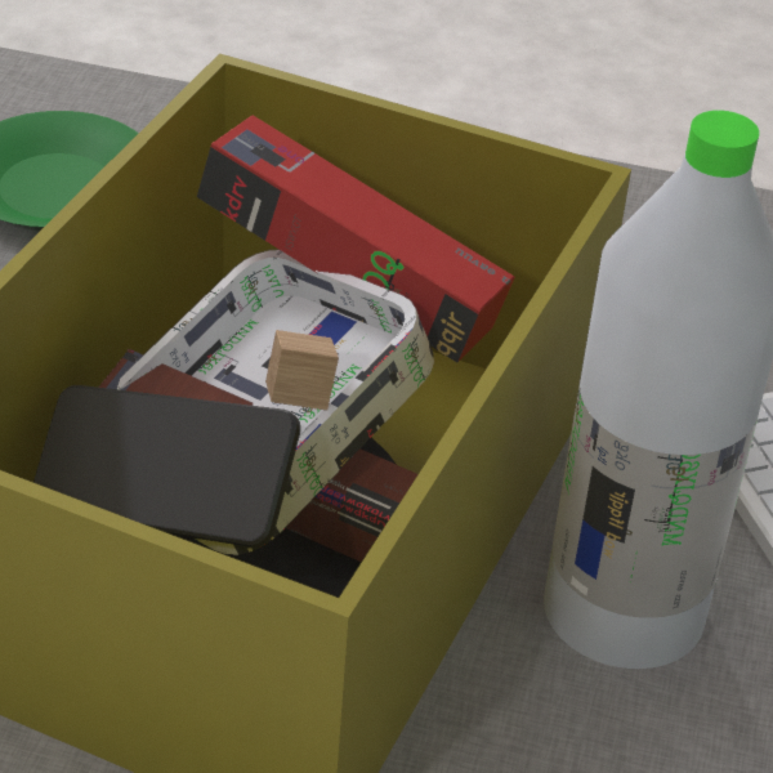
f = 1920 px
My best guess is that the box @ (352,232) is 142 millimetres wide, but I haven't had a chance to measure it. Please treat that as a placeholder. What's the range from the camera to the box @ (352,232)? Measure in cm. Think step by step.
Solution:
Physical size ≈ 5.2 cm
Edges: (328, 273), (378, 193)
Size in pixels = √((378 − 328)² + (273 − 193)²) = 94 px
Depth = focal length × physical size / size in pixels = 1920 × 5.2 / 94 = 106.2 cm
